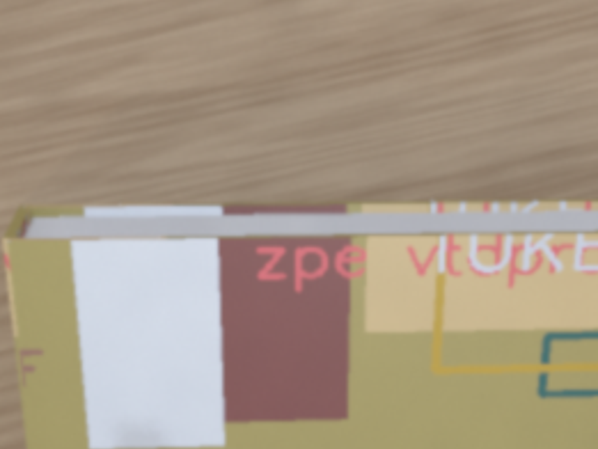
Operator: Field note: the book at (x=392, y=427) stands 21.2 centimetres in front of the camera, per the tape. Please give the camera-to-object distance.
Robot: From what you told me, 21.2 centimetres.
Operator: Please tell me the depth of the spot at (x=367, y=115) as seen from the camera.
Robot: Depth: 19.7 centimetres.
